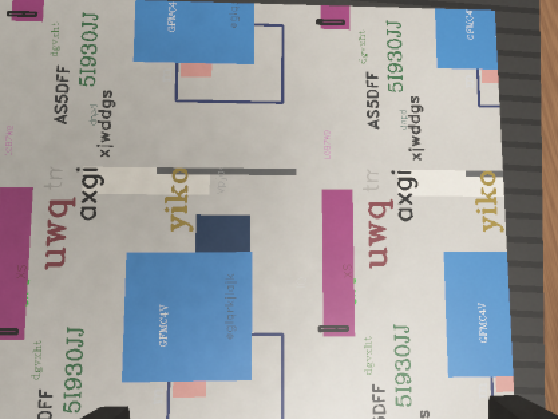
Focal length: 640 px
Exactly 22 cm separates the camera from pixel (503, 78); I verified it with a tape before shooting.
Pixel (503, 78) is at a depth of 22 cm.
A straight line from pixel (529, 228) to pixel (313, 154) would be 8 cm long.
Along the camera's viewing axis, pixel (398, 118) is 22 cm out.
